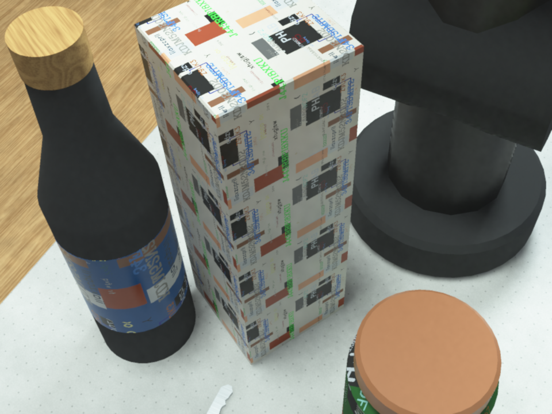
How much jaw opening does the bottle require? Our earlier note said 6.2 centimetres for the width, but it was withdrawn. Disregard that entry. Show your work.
Distance from the camera ≈ 34.6 cm
Edge pixels: (42, 210), (154, 157)
Size in pixels = sqrt((154 - 42)^2 + (210 - 157)^2) = 124 px
Focal length ≈ 730 px
Physical size = distance from the camera * size in pixels / focal length = 34.6 * 124 / 730 = 5.9 cm
